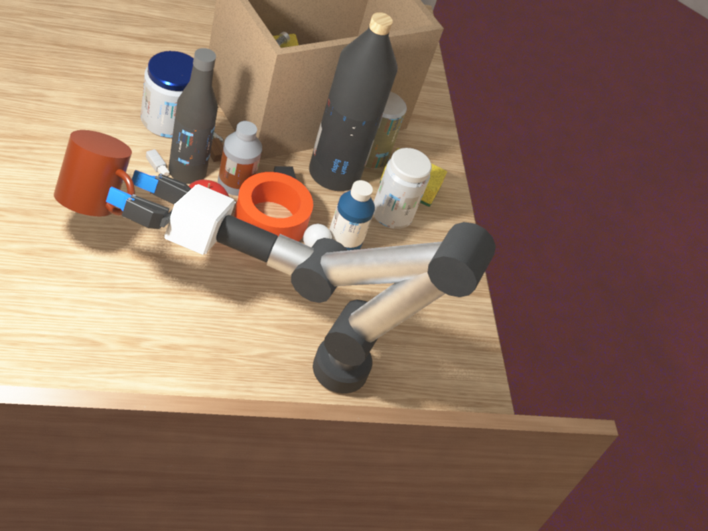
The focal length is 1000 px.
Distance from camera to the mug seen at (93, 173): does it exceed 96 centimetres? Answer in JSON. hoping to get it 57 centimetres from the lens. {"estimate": true}
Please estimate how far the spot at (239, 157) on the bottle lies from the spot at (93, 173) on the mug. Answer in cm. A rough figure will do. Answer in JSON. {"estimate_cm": 26}
